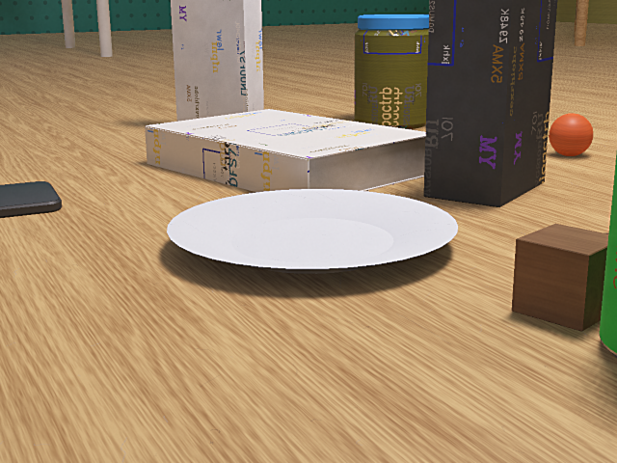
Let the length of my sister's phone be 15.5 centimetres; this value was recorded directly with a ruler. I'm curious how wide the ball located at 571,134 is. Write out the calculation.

Depth ≈ 76.2 cm
Opposite edges: (555, 150), (586, 119)
Apparent size = √((586 - 555)² + (150 - 119)²) = 44 px
Focal length ≈ 830 px
Real size = depth · apparent size / focal length = 76.2 · 44 / 830 = 4.0 cm
